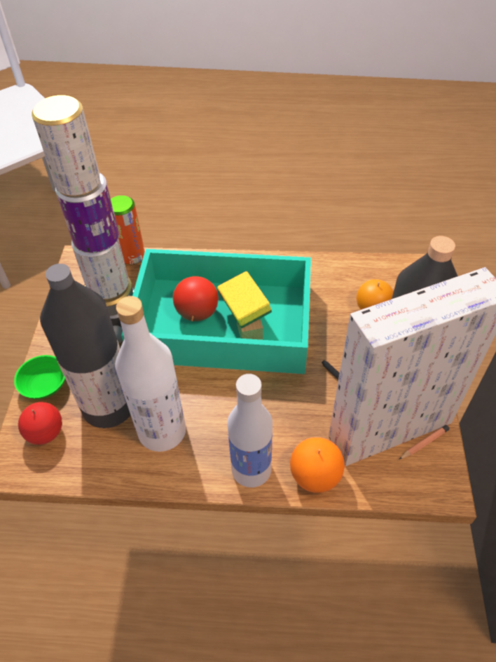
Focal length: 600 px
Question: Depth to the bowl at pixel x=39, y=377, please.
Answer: 100.8 centimeters

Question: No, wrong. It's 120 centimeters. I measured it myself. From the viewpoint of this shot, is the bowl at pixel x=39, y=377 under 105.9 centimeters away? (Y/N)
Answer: N

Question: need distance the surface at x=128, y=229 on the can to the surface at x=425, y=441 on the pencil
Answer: 74.9 centimeters

